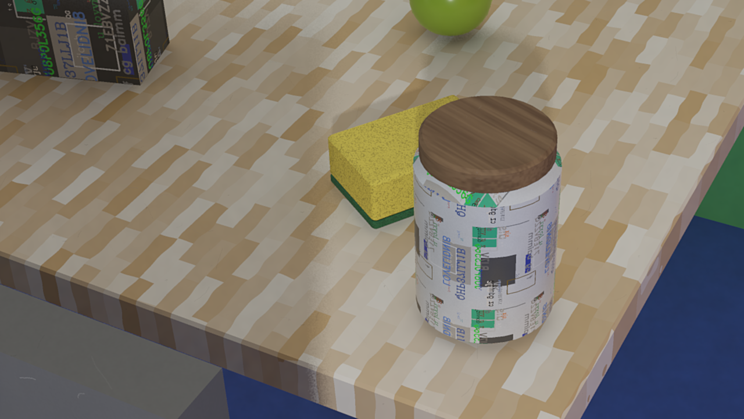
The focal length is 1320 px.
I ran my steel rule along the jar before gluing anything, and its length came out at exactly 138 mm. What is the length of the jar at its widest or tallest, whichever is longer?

138 mm

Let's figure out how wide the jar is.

78 mm

